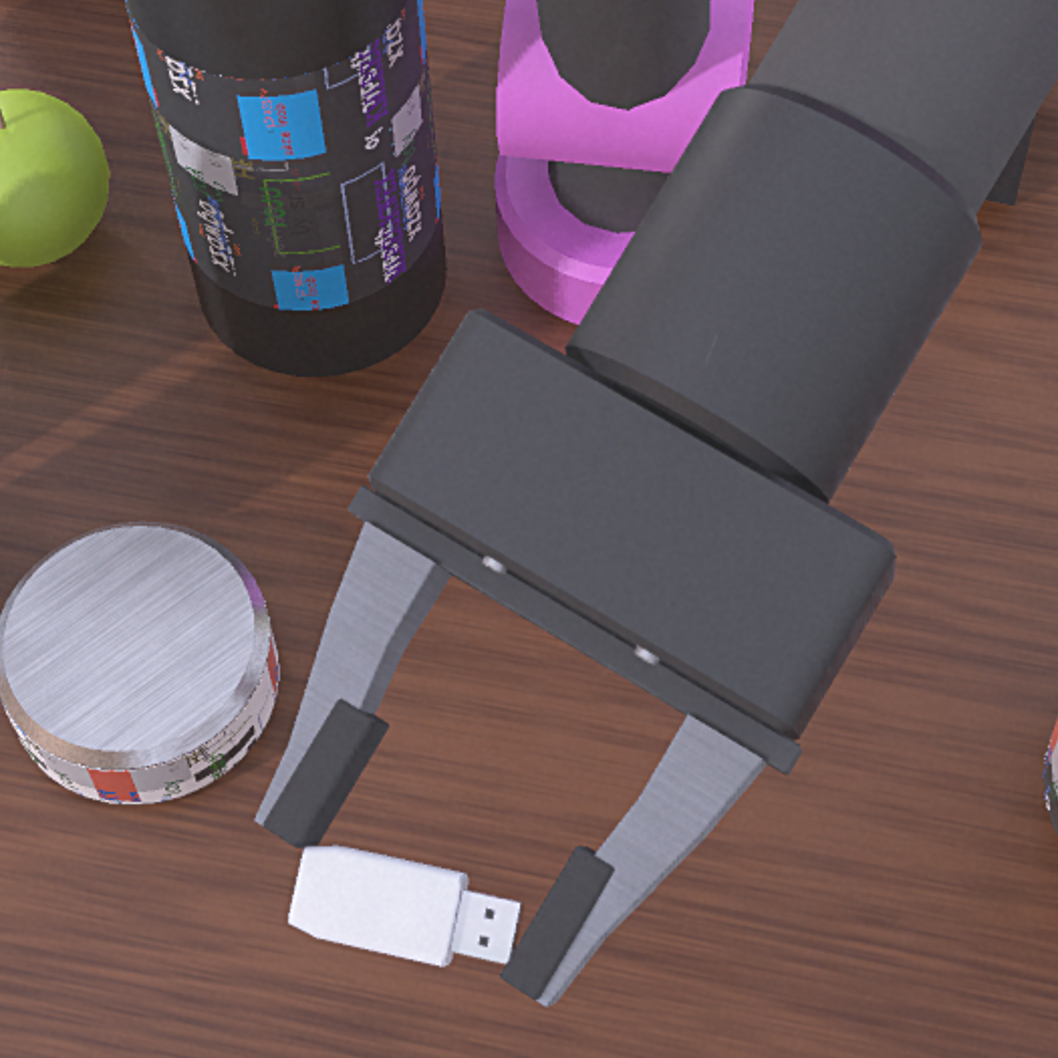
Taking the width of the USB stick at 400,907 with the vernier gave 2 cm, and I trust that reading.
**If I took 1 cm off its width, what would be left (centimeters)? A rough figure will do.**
1 cm

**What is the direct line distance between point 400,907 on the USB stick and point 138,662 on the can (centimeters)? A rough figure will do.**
32 cm

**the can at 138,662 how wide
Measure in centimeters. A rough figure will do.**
9 cm

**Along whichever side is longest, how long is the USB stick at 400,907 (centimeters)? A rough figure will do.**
5 cm

